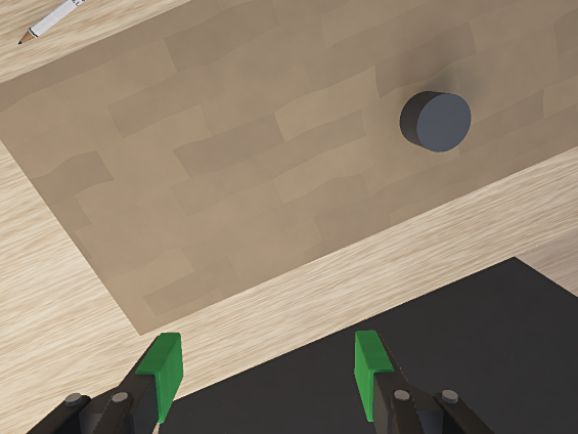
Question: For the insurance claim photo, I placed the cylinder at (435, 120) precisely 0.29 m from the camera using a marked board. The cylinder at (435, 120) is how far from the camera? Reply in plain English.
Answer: The answer is 0.29 m.

